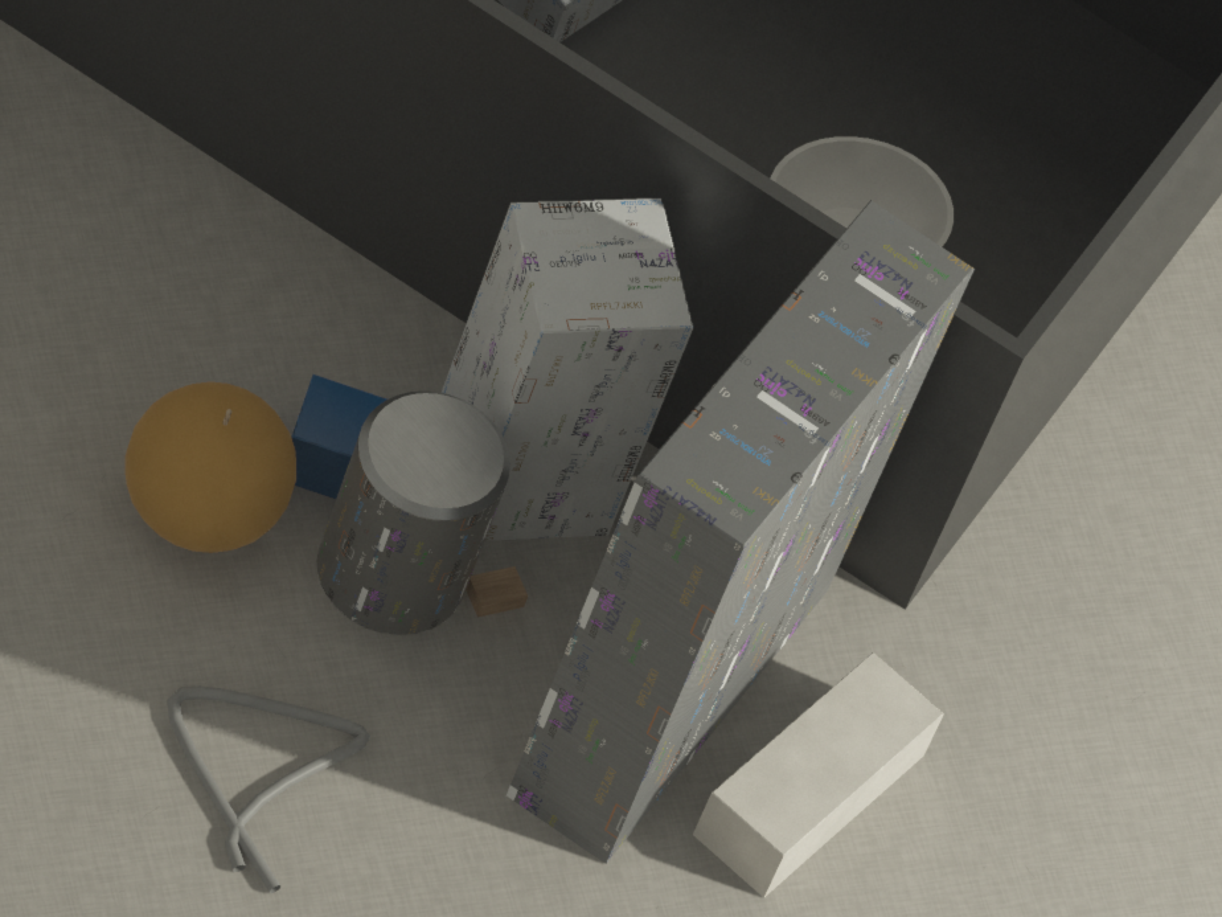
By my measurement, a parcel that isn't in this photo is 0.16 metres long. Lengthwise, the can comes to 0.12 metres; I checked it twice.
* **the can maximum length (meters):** 0.12
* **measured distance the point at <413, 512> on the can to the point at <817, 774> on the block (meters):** 0.23
